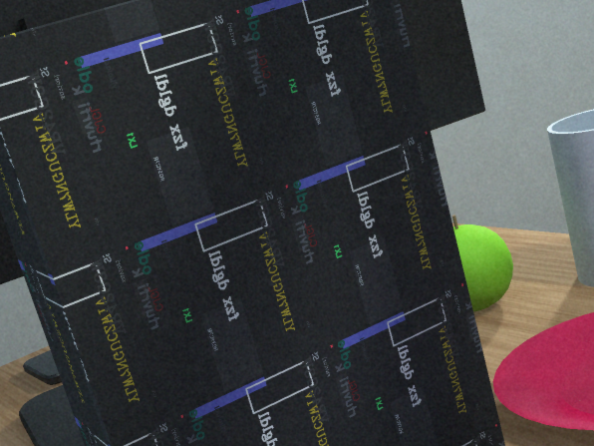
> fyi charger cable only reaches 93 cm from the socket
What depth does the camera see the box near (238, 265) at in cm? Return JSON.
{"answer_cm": 47.1}
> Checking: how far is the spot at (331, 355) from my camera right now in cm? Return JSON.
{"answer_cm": 49.8}
